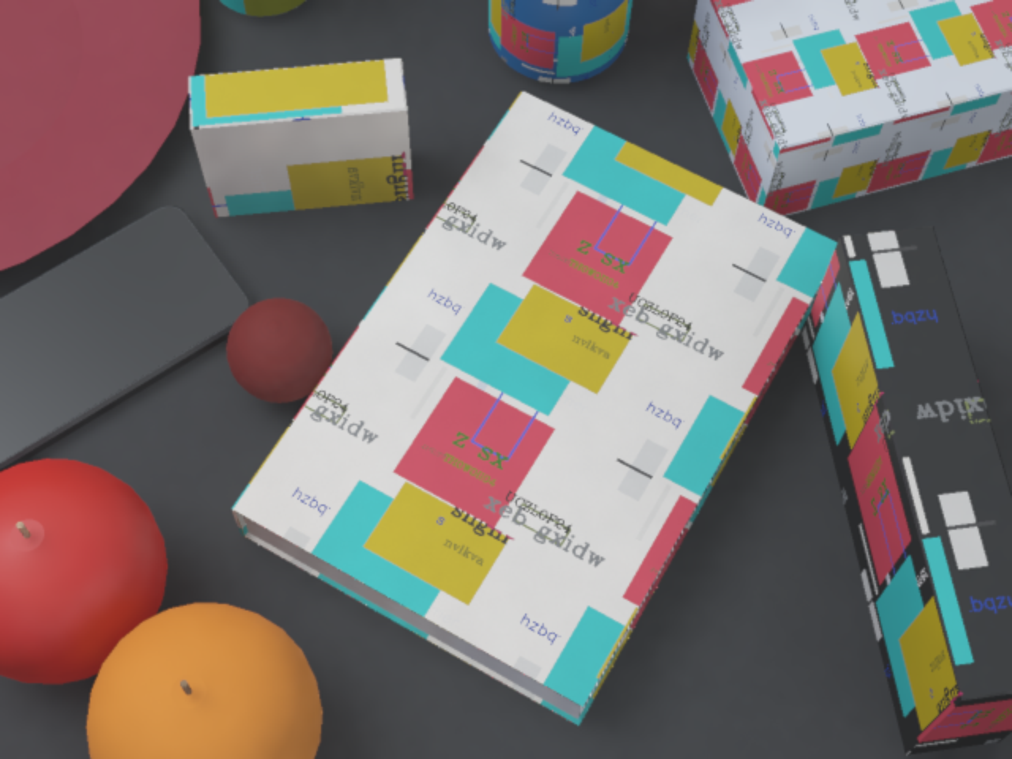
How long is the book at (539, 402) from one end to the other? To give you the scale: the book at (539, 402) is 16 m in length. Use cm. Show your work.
16 m can't be right, so I'll go by the picture.
Distance from the camera: about 67.1 cm
Edges: (401, 623), (662, 158)
Size in pixels = sqrt((662 - 401)^2 + (623 - 158)^2) = 533 px
Focal length: about 1640 px
Real size = distance from the camera * size in pixels / focal length = 67.1 * 533 / 1640 = 21.8 cm
